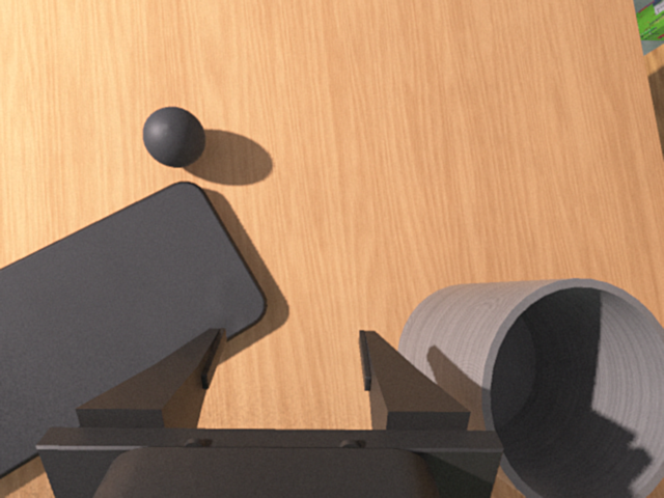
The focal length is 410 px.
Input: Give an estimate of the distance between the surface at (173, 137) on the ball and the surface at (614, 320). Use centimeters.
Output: 19.1 cm.
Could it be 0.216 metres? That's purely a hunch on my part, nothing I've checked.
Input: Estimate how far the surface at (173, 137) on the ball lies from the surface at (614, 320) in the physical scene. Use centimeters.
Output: 19.1 cm.
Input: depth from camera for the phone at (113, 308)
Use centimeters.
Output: 17.3 cm.
